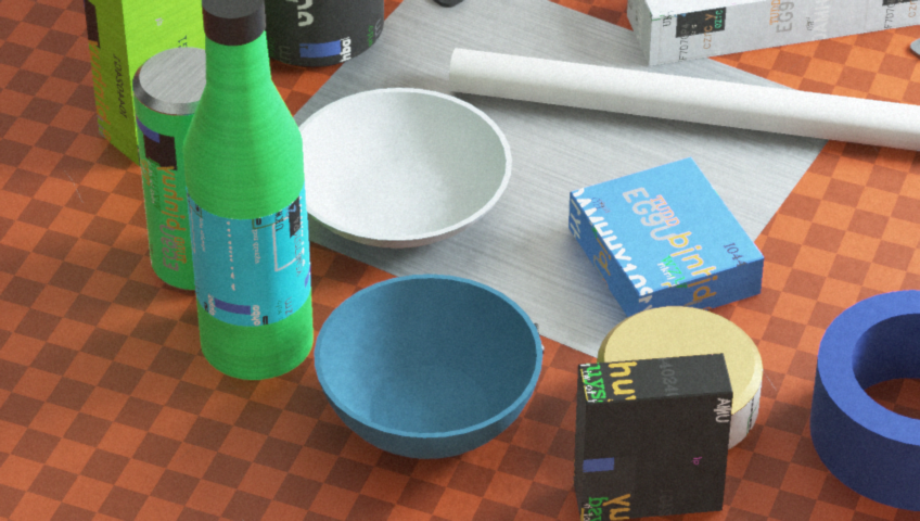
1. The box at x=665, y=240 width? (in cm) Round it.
8
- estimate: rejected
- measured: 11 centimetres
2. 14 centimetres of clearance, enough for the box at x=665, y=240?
Yes.
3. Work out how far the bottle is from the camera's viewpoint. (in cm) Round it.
190
